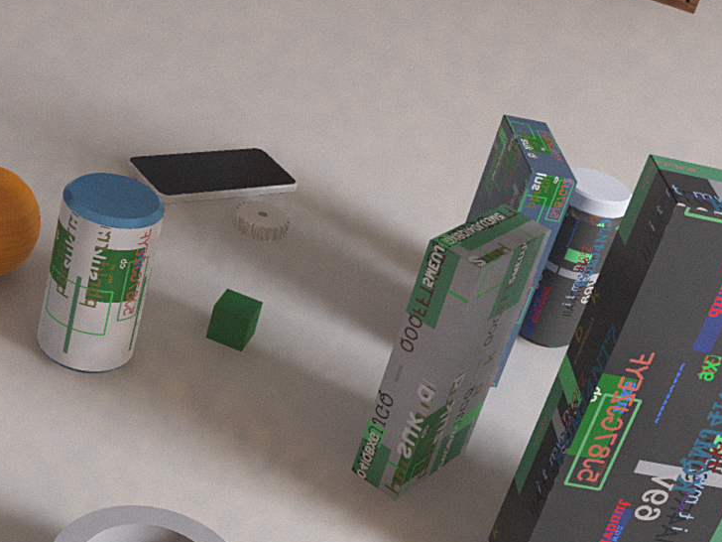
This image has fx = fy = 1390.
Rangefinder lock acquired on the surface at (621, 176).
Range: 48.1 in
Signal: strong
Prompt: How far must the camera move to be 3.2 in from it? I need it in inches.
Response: 44.9 in.

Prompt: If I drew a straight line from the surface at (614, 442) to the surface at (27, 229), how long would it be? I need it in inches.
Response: About 14.3 in.

